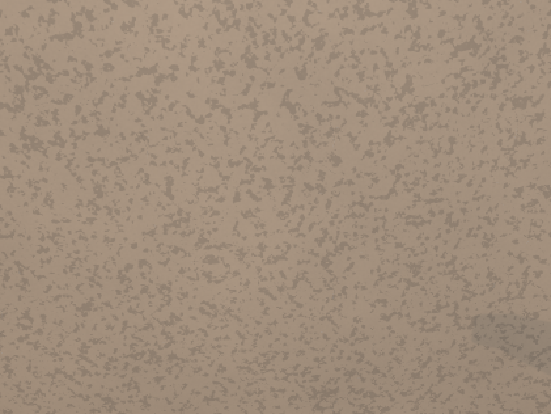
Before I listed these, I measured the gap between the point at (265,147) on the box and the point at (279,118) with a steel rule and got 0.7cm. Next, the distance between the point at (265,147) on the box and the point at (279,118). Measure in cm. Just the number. 0.7
